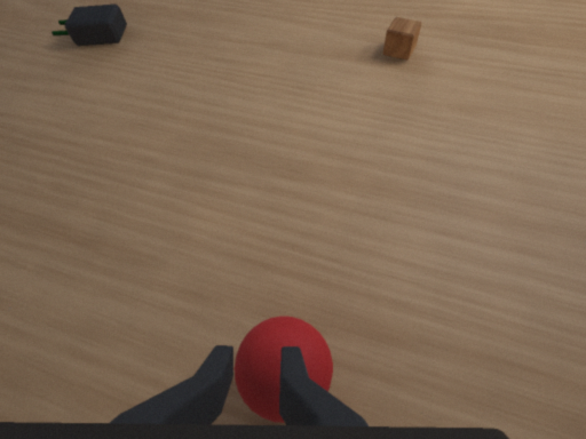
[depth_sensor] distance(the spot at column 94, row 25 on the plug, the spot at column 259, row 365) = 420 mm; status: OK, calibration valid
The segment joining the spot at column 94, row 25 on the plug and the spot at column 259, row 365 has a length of 420 mm.
